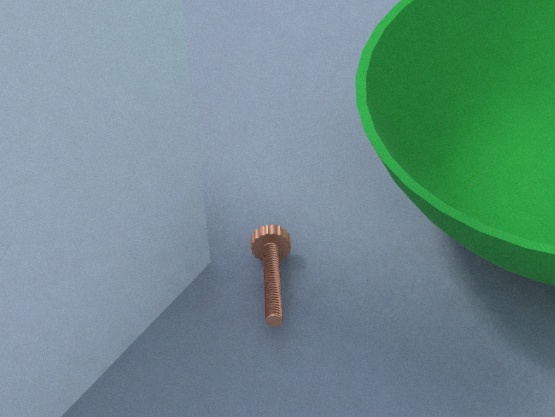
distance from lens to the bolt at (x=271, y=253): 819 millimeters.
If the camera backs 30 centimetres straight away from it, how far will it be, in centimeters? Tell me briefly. Going by the figure you gave, it's 111.9 centimetres.
